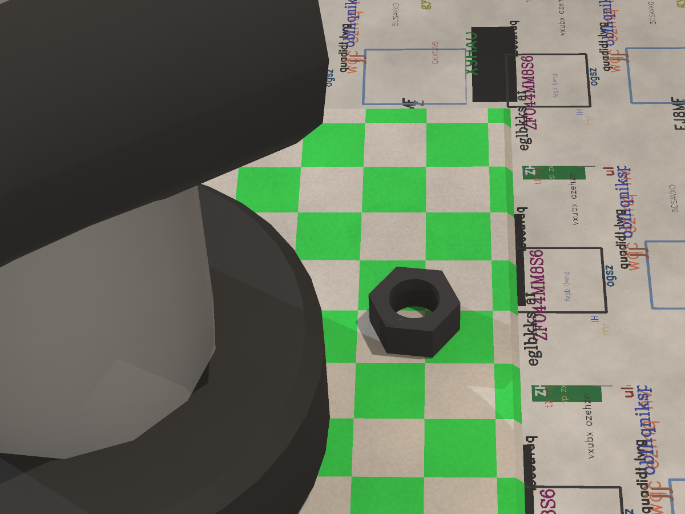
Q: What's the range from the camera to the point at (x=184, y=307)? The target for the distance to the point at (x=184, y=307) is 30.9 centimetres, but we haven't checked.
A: 37.5 centimetres.
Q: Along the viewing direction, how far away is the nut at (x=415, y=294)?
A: 44.9 centimetres.
